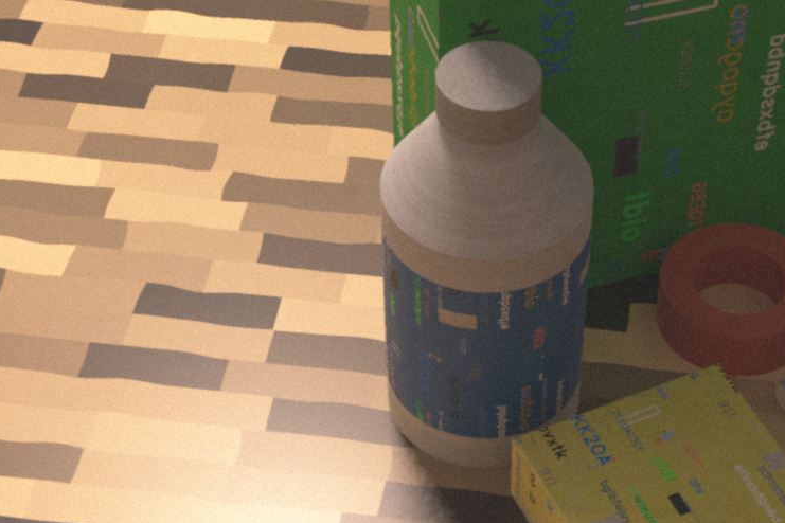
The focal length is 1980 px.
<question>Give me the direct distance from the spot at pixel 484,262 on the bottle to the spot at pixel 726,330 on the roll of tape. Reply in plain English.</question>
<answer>Somewhere around 118mm.</answer>
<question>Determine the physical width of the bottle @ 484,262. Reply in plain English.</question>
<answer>That'd be about 61mm.</answer>
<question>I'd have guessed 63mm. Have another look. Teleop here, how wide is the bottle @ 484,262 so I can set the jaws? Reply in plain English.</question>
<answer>Roughly 61mm.</answer>
